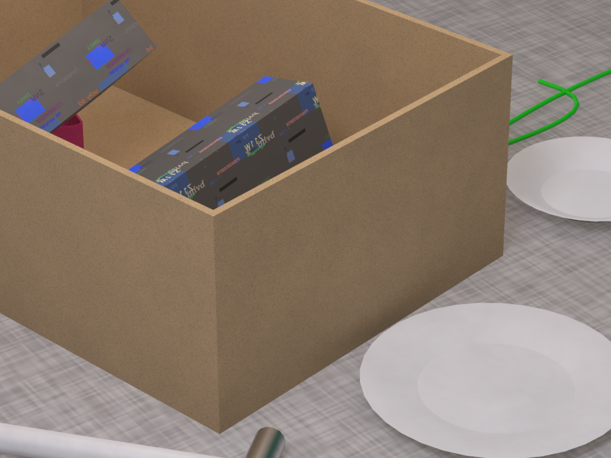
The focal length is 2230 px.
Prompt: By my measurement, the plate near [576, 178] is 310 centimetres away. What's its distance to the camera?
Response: 310 centimetres

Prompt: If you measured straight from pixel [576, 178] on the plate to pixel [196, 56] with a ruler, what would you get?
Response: 57 centimetres

